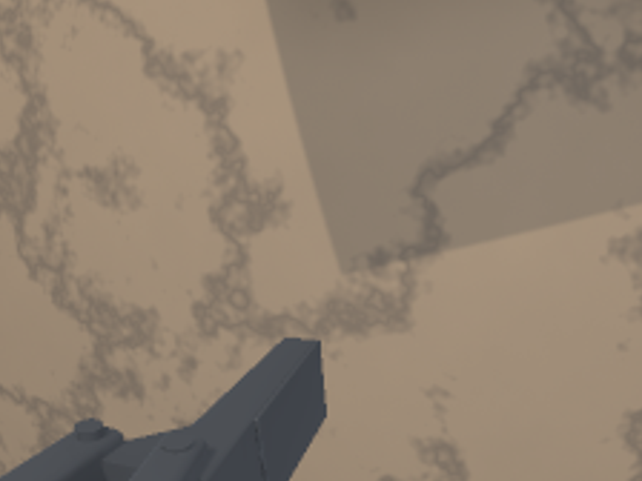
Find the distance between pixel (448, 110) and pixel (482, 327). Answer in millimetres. Just about 79 mm.
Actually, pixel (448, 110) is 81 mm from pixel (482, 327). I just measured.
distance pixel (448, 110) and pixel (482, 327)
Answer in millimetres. It's 81 mm.
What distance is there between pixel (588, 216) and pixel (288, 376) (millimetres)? Straight line: 147 mm.
